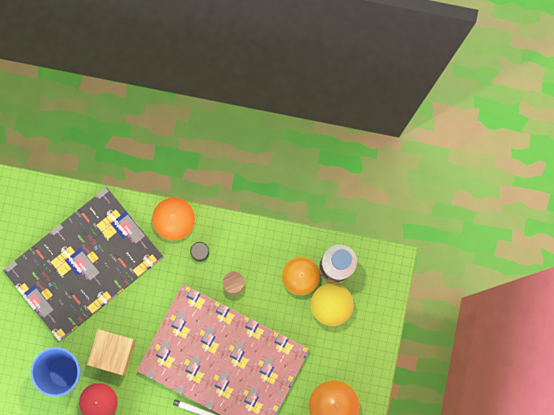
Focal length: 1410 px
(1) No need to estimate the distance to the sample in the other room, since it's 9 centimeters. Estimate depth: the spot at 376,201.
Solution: Around 318 centimeters
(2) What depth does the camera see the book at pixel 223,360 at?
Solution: Around 219 centimeters
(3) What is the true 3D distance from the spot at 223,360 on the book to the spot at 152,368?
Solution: Around 11 centimeters
